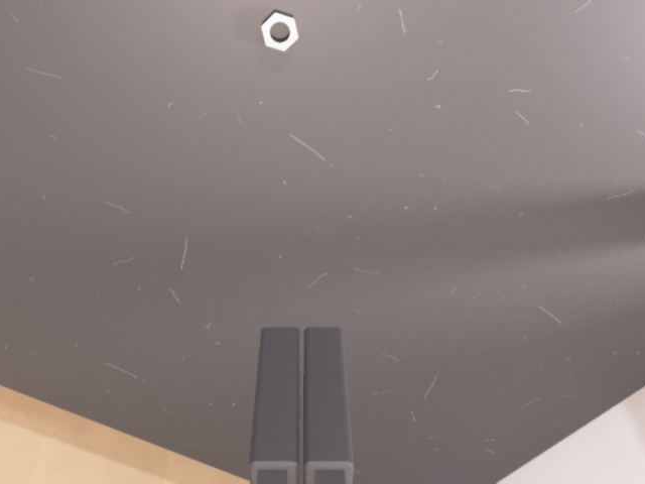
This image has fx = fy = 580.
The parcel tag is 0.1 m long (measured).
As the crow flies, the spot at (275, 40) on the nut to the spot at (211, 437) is 0.39 m.
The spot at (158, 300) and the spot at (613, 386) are 0.435 m apart.
